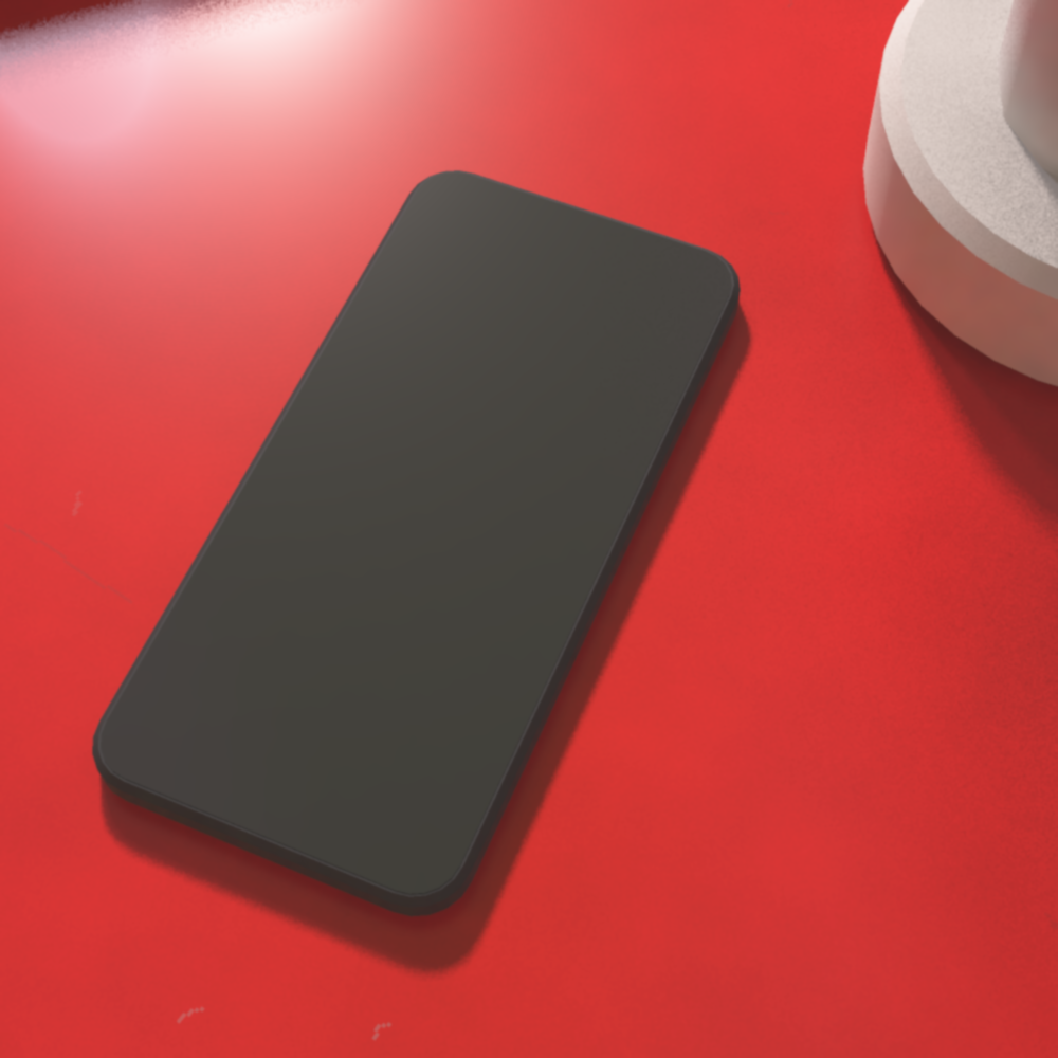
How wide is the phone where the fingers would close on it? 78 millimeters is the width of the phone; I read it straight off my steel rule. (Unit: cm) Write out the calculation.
True span ≈ 7.8 cm, as given
Answer: 7.8 cm
